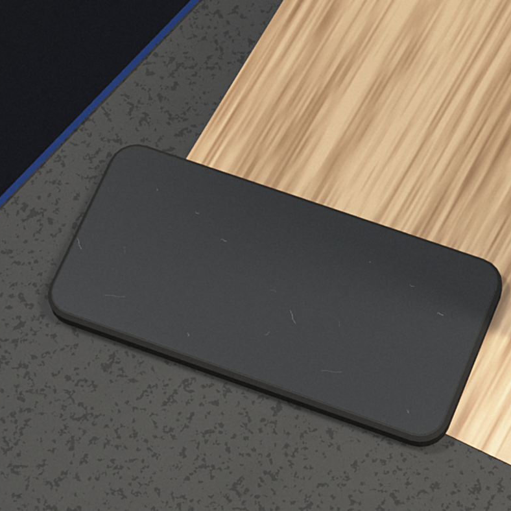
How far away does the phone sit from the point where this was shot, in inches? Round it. roughly 33 in
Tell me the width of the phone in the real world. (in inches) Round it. roughly 3 in
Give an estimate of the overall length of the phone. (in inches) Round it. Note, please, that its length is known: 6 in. 6 in
